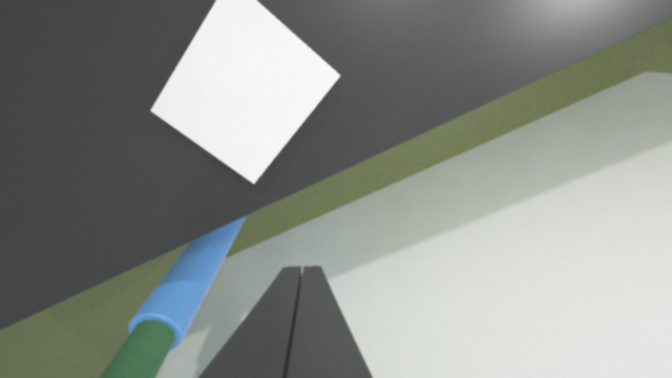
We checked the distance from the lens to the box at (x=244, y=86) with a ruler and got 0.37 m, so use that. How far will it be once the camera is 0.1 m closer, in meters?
0.27 m
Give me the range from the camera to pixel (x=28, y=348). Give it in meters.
1.484 m
